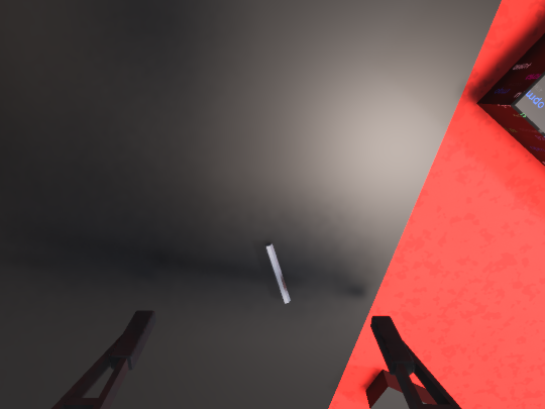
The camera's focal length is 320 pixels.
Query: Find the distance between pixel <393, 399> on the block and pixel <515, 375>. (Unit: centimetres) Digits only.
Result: 7.4
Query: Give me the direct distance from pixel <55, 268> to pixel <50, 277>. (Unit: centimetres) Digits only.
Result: 0.7
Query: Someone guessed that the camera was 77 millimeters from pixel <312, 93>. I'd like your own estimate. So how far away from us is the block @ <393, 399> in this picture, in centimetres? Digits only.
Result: 18.8
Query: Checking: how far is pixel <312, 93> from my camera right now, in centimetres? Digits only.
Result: 14.5
